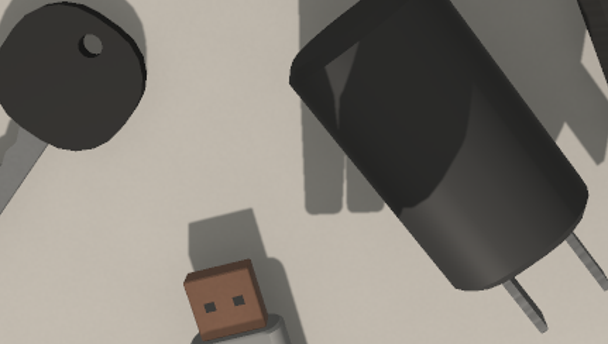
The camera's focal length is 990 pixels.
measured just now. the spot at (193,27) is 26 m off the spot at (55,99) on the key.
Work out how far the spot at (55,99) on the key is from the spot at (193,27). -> Roughly 26 millimeters. The 26 m figure must have the wrong number or unit.
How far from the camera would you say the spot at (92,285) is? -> 184 millimeters
